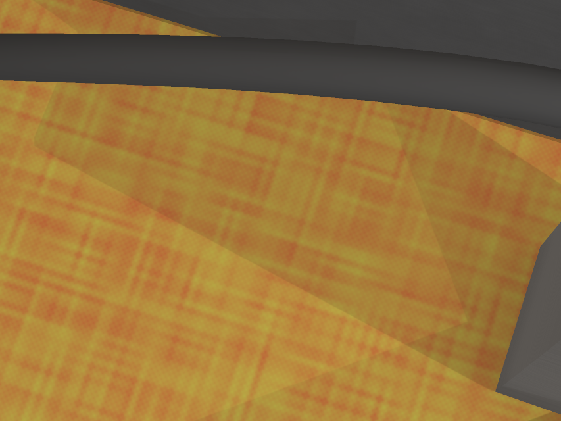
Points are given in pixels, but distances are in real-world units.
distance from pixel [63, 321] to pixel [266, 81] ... 19.9 cm
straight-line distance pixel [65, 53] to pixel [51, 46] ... 0.6 cm
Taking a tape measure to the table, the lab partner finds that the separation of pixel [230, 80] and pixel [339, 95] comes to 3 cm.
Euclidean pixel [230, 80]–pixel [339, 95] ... 3 cm
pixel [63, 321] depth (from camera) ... 51.4 cm
